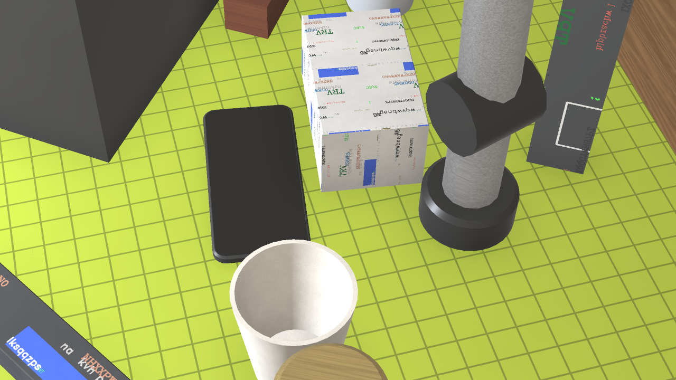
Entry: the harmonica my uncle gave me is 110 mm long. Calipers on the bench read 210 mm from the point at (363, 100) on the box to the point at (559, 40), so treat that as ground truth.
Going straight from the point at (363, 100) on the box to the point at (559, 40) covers 210 mm.
